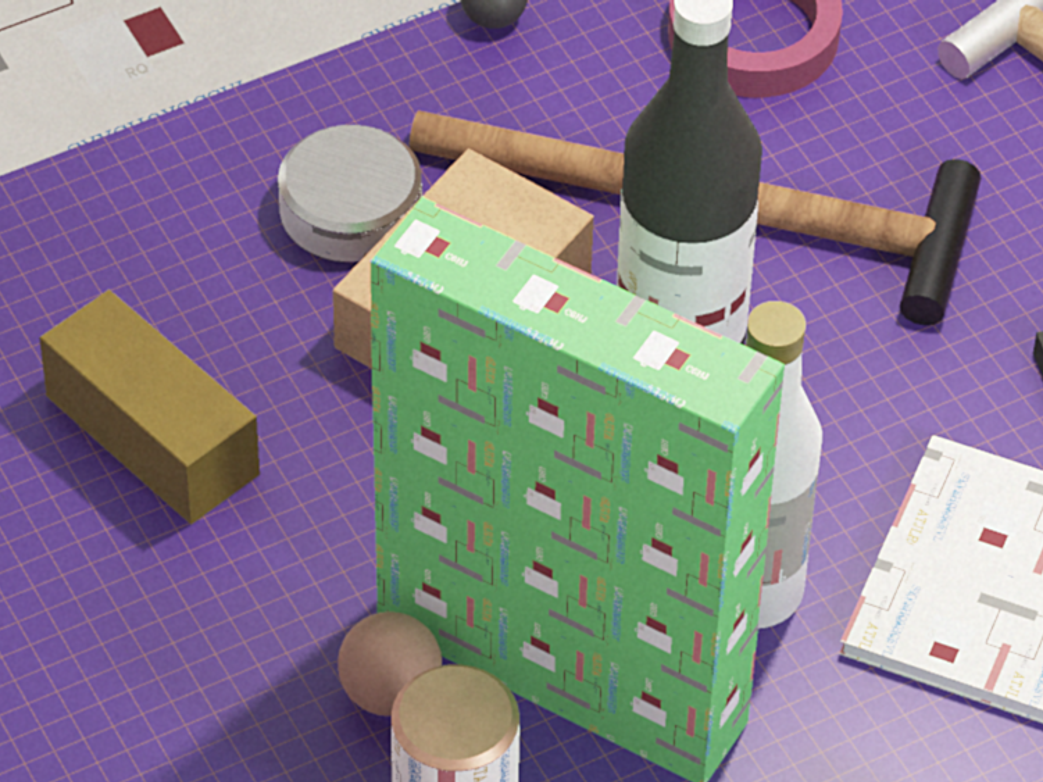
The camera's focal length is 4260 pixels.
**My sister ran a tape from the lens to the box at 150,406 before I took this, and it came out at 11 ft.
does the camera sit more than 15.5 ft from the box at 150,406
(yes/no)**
no

